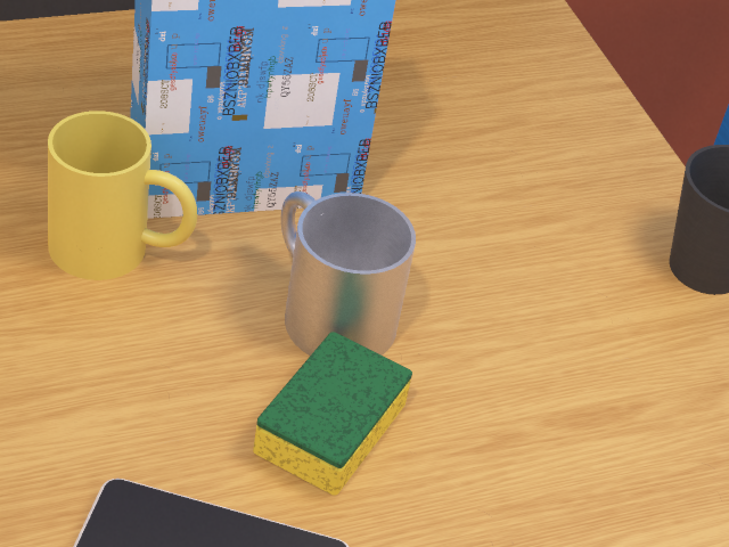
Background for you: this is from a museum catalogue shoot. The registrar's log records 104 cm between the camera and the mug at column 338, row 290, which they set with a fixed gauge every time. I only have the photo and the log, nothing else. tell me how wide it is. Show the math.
Distance ≈ 104.0 cm (from the question)
Edge pixels: (291, 273), (408, 273)
Size in pixels = 408 - 291 = 117 px
Focal length ≈ 1590 px
Physical size = distance × size in pixels / focal length = 104.0 × 117 / 1590 = 7.7 cm
